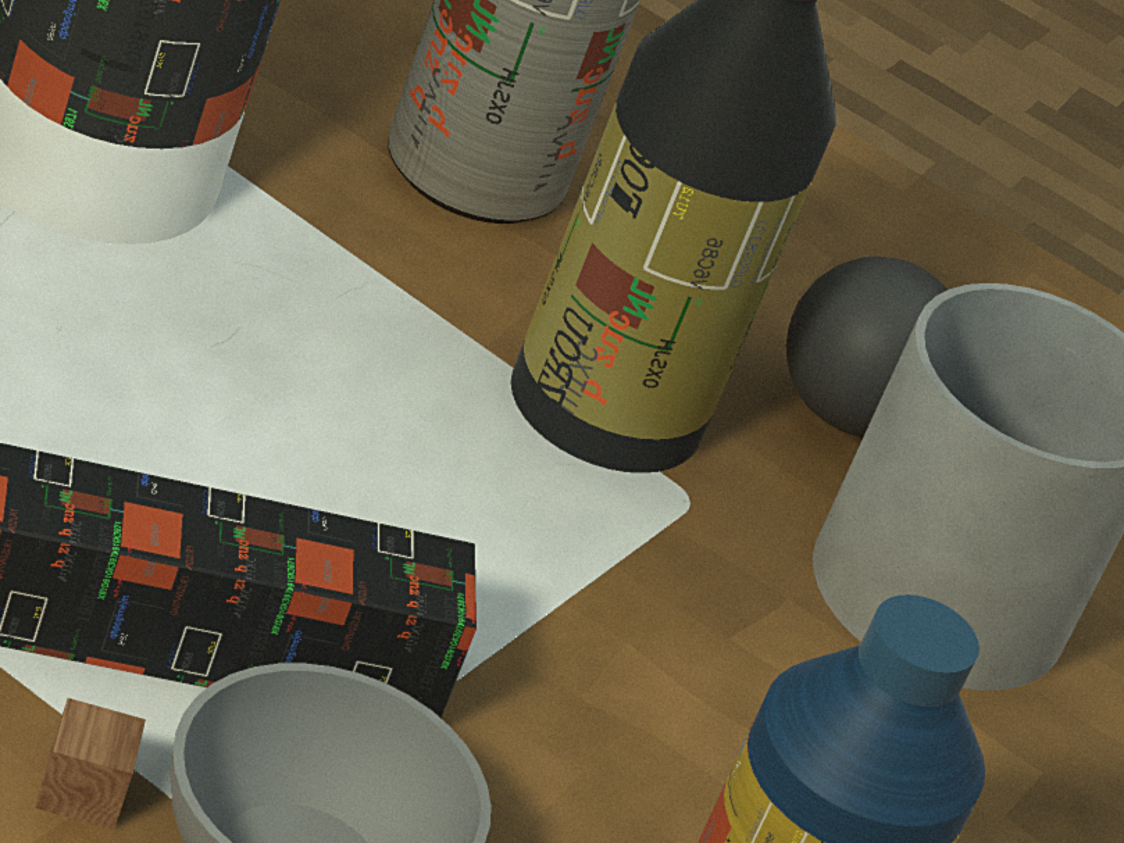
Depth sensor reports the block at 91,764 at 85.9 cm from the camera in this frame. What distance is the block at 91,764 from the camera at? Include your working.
Depth ≈ 85.9 cm (as stated)
Answer: 85.9 cm
